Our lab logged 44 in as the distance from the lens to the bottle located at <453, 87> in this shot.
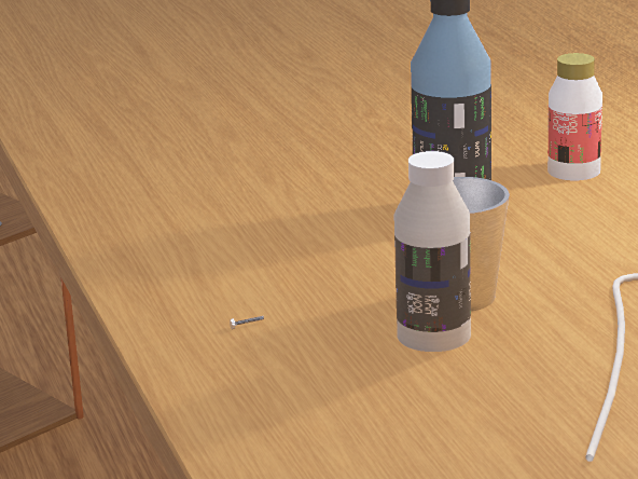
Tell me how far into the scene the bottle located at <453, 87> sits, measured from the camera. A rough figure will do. 44 in.
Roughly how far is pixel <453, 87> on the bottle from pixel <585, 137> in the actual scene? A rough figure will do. 5 in.
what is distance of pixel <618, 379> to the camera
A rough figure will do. 38 in.
